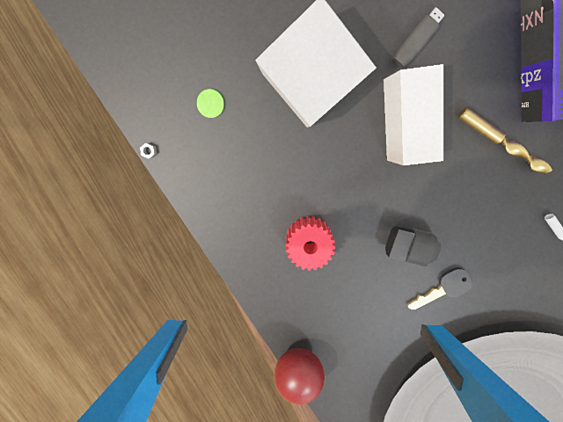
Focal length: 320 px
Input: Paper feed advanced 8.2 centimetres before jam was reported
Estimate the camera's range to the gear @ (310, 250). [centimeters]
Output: 24.1
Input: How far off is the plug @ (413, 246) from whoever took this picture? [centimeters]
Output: 23.3
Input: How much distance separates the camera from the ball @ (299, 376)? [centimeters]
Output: 24.2
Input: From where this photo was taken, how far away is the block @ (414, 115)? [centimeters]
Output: 19.4
